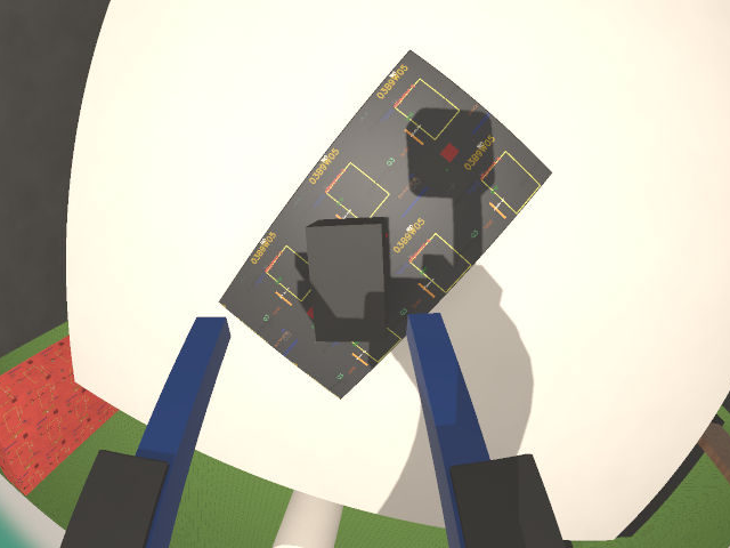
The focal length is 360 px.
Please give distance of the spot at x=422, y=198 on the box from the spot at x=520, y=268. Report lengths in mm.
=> 124 mm.
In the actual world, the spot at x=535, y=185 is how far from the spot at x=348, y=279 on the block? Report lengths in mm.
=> 134 mm.
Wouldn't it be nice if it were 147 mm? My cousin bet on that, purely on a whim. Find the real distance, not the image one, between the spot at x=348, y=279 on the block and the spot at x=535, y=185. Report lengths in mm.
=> 134 mm.
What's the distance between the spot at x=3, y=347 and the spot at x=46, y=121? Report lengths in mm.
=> 362 mm.
